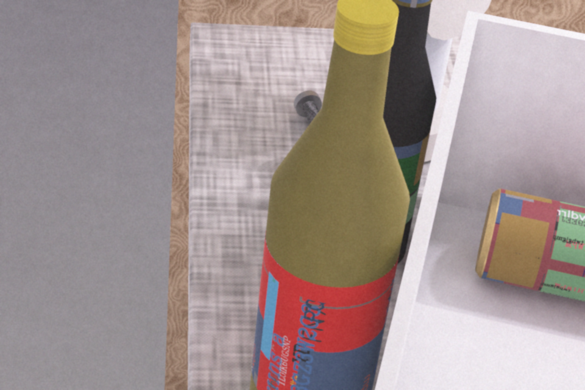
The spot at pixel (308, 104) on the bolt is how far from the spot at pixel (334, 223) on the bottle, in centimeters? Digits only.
39.5
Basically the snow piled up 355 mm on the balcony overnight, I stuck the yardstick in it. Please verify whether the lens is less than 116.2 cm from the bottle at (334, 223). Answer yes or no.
Yes
